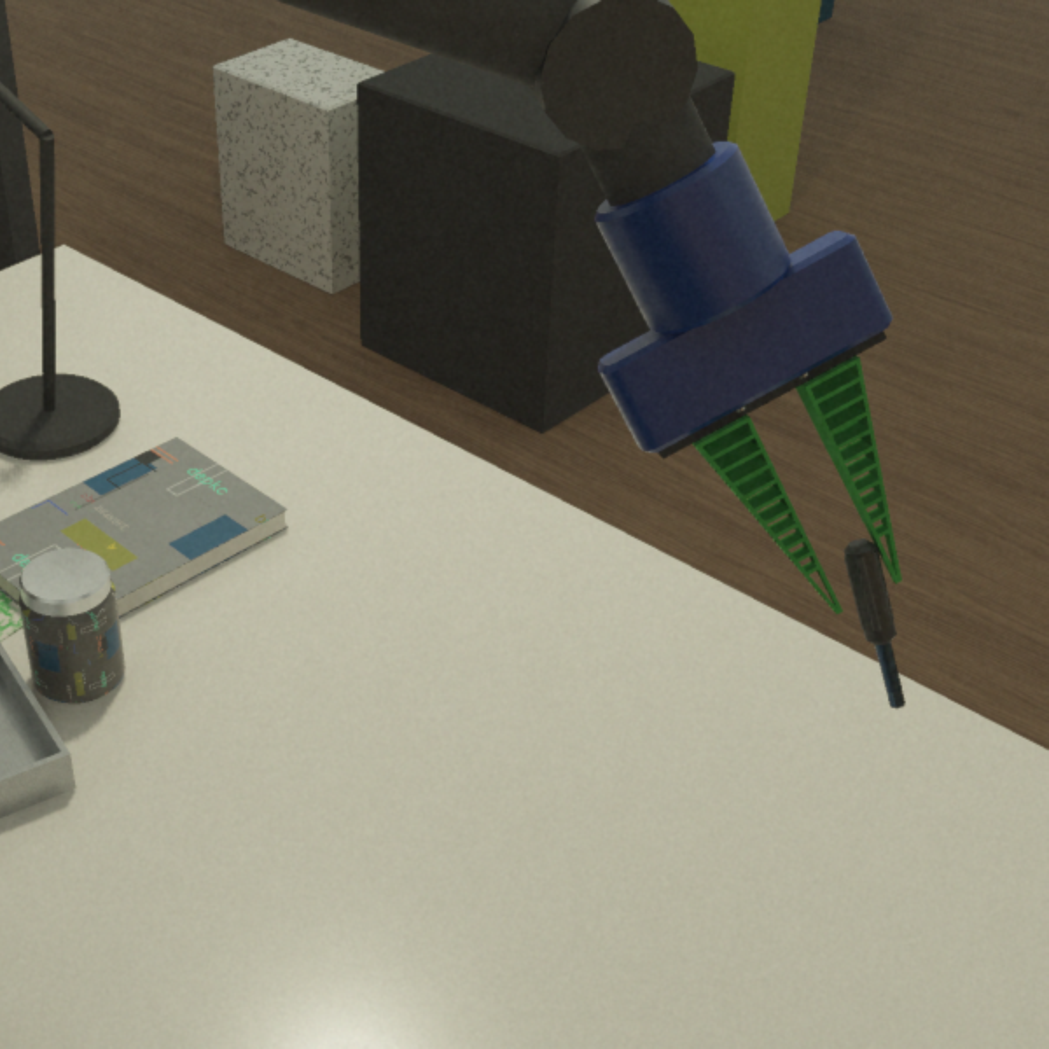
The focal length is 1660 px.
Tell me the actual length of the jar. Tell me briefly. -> The span of the jar along its longest direction is 11cm.
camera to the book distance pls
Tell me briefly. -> The range from the camera to the book is 134.2cm.
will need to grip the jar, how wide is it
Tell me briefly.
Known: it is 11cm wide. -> Edge to edge, the jar spans 11cm.
